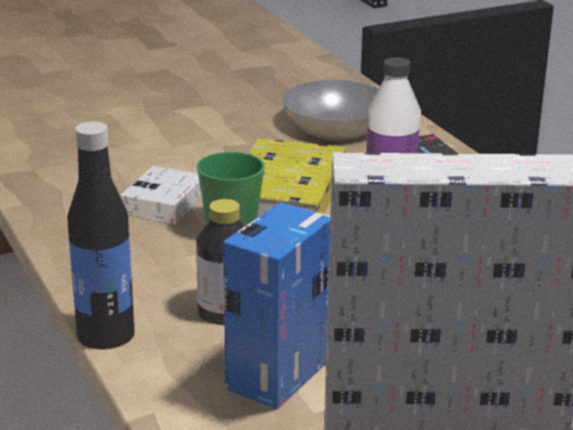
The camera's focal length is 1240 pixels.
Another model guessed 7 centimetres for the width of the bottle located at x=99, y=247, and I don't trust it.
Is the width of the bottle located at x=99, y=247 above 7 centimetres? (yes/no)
No.

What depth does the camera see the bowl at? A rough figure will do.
179 centimetres.

